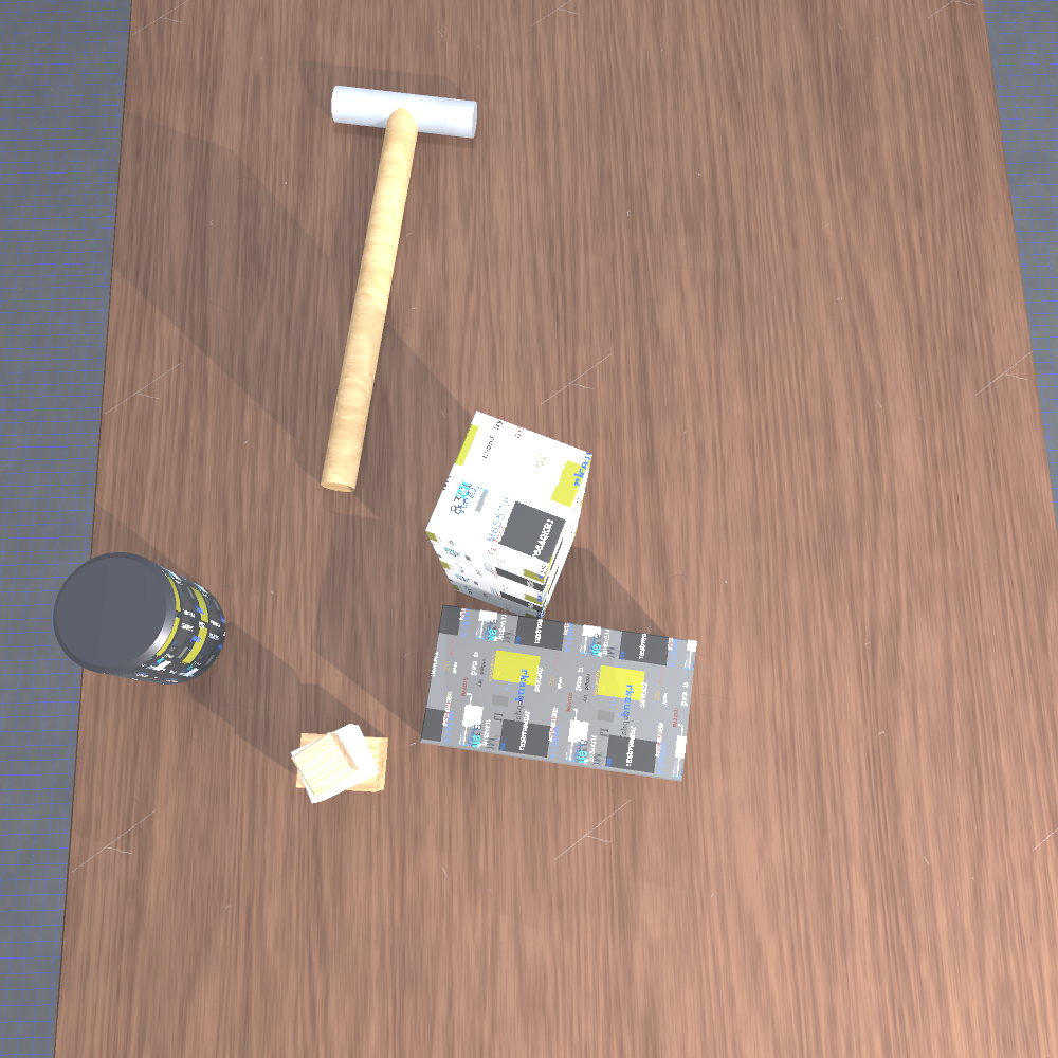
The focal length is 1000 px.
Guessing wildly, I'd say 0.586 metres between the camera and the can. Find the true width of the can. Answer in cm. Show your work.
Distance ~ 60.2 cm
Endpoints: (125, 677), (154, 563)
Size in pixels = sqrt((154 - 125)**2 + (677 - 563)**2) = 118 px
Real size = distance * size in pixels / focal length = 60.2 * 118 / 1000 = 7.1 cm
